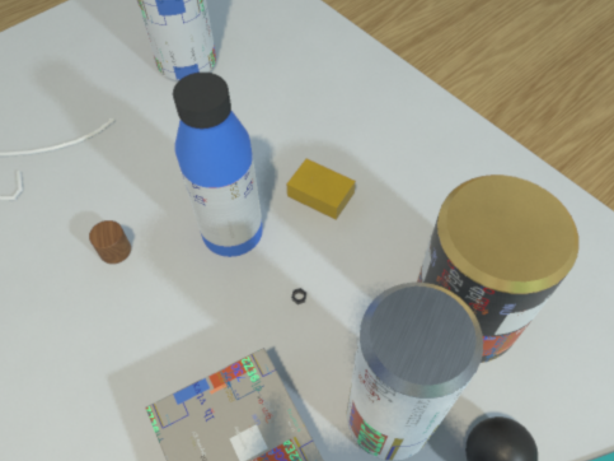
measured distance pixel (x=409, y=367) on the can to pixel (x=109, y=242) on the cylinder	246 millimetres
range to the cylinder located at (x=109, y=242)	401 millimetres
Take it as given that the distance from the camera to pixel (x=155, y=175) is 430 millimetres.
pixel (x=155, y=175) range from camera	430 millimetres
